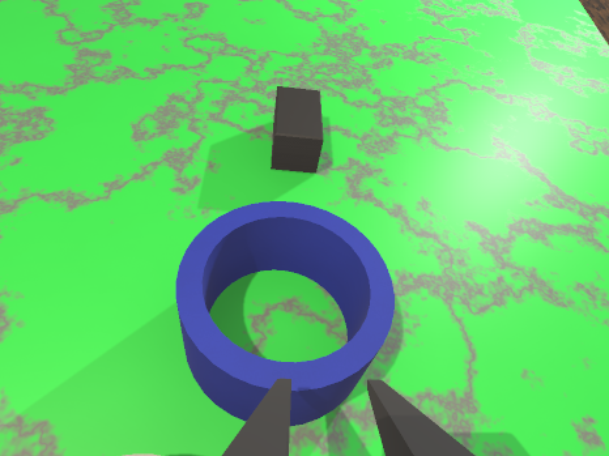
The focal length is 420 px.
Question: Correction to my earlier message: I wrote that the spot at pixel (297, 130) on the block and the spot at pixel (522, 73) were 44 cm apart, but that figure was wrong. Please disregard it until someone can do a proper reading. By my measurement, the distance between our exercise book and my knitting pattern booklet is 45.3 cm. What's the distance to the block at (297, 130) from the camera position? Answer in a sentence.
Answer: The camera is 28.7 cm from the block at (297, 130).

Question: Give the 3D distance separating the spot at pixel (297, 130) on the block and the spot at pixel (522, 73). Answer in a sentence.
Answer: The distance is about 31.5 cm.

